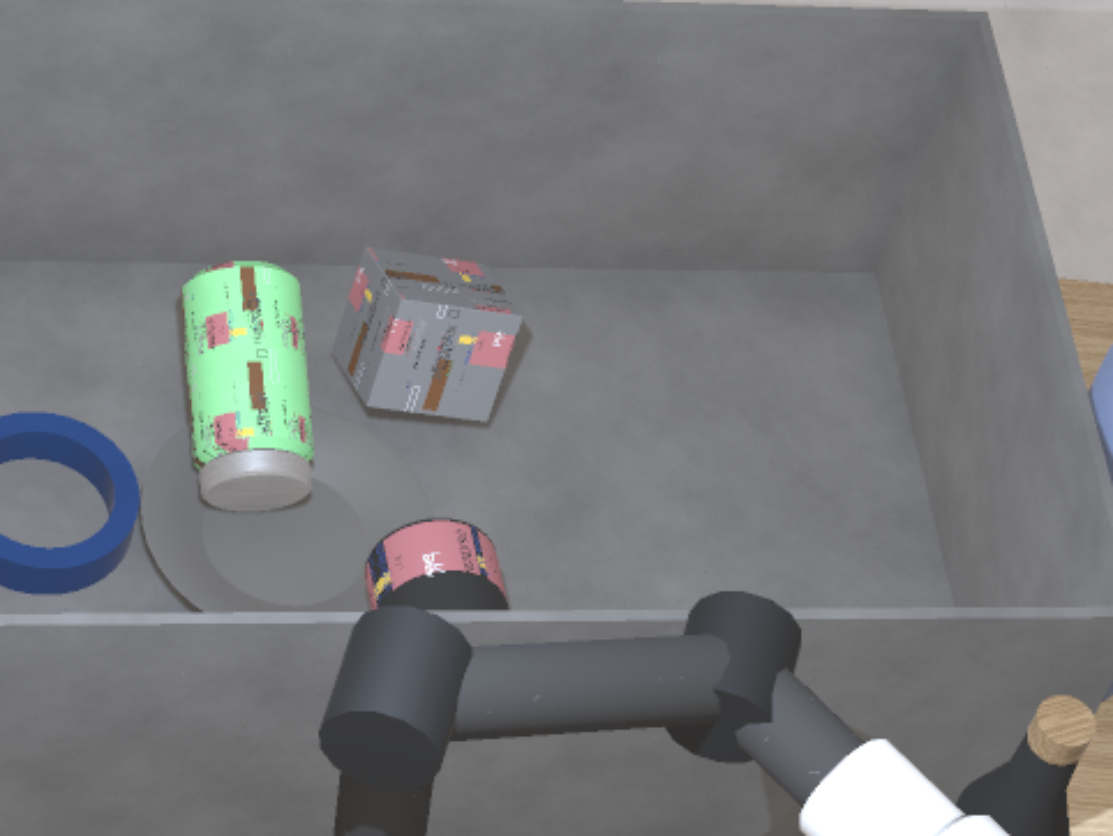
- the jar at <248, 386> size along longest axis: 13 cm
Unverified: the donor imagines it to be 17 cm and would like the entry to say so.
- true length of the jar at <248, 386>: 13 cm
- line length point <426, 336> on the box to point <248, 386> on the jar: 11 cm
